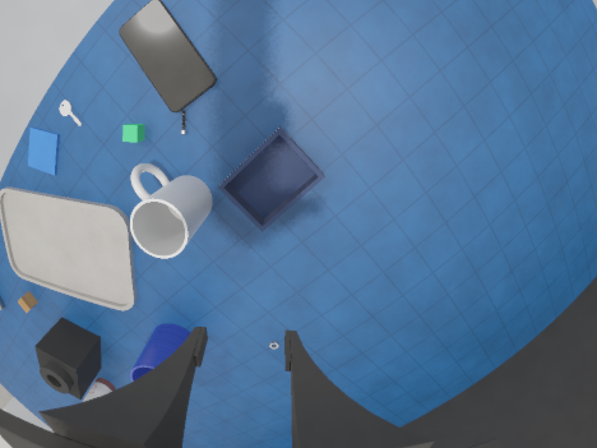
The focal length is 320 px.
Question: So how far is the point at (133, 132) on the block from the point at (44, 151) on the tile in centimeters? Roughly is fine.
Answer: Around 18 cm.

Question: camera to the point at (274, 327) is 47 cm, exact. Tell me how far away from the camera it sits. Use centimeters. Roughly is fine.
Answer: 47 cm.

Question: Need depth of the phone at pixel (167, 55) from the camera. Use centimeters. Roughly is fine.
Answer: Around 32 cm.

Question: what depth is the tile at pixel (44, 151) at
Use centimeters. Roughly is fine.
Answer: Around 36 cm.

